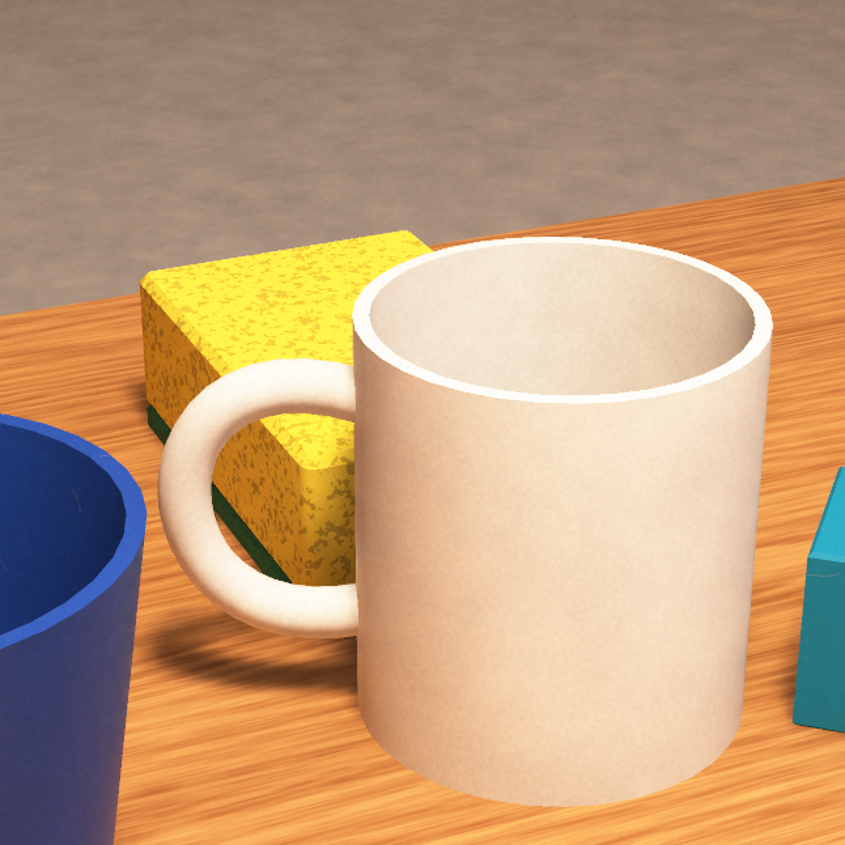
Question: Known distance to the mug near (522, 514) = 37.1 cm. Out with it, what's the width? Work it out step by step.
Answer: Depth ≈ 37.1 cm (as stated)
Edge pixels: (157, 490), (755, 537)
Apparent size = √((755 - 157)² + (537 - 490)²) = 600 px
Focal length ≈ 2310 px
Real size = depth × apparent size / focal length = 37.1 × 600 / 2310 = 9.6 cm
